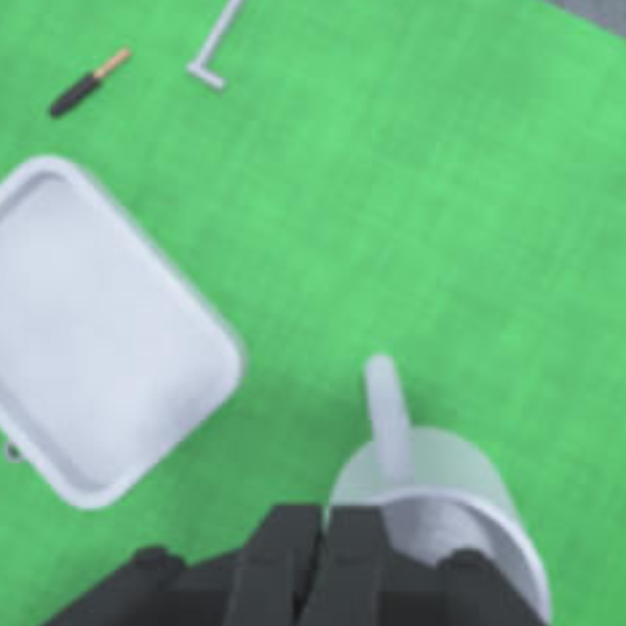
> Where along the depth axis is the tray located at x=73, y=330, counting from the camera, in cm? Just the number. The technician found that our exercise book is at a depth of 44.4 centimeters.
31.4
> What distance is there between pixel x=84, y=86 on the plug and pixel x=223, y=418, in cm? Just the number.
15
